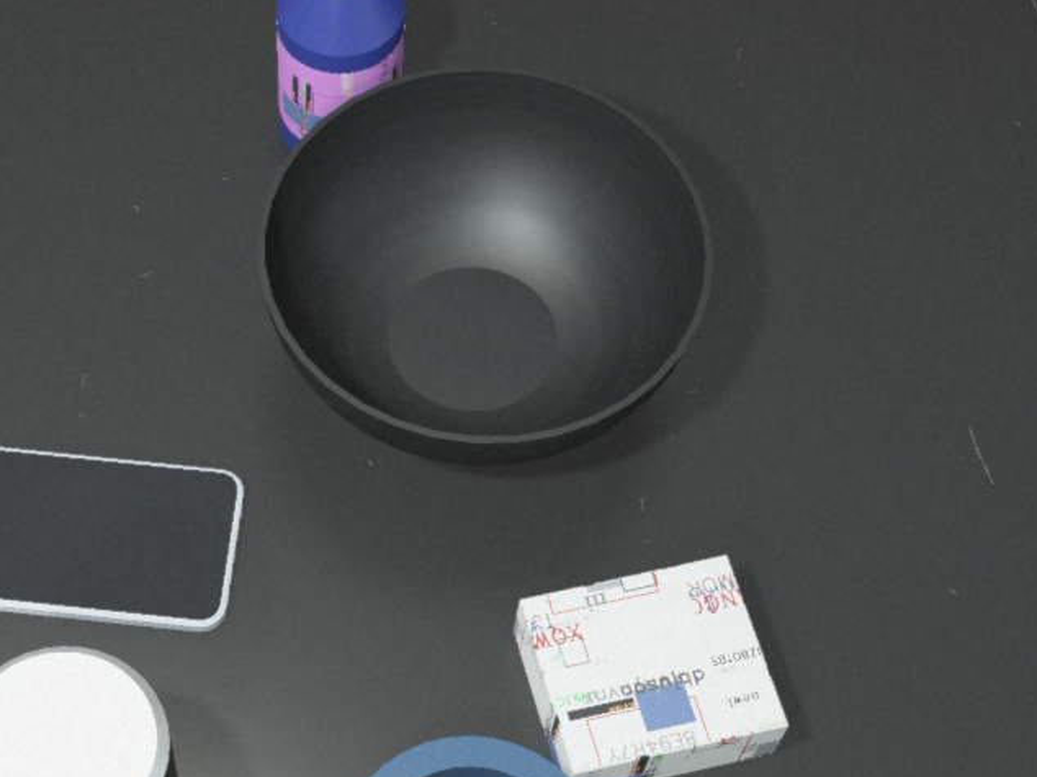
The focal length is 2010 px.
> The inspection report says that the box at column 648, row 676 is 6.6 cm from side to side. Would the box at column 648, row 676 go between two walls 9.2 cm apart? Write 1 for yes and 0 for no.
1
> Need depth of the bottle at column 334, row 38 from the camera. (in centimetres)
62 cm.
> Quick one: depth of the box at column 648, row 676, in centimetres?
57 cm.
